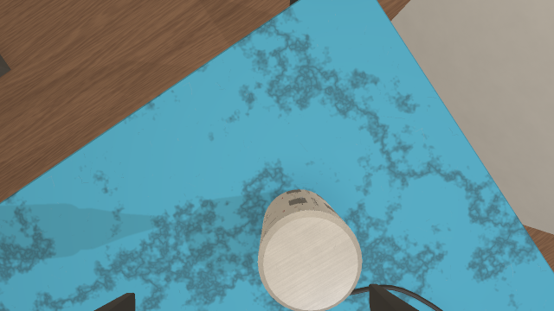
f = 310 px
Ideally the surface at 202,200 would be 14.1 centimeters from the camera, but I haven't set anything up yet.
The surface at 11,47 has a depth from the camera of 124 centimeters.
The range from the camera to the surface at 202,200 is 32.6 centimeters.
